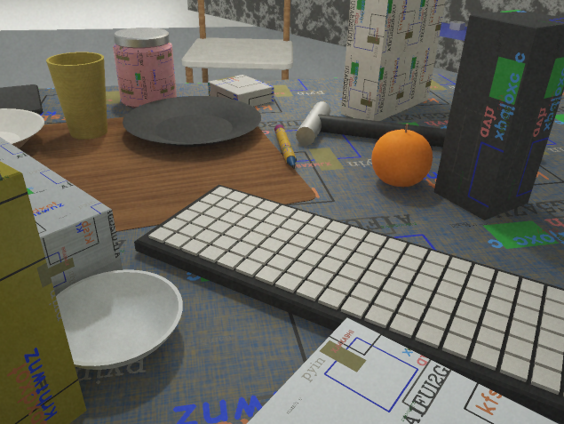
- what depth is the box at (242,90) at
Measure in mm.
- 800 mm
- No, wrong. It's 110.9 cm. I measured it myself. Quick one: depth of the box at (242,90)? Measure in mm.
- 1109 mm
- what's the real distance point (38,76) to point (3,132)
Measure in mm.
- 4118 mm
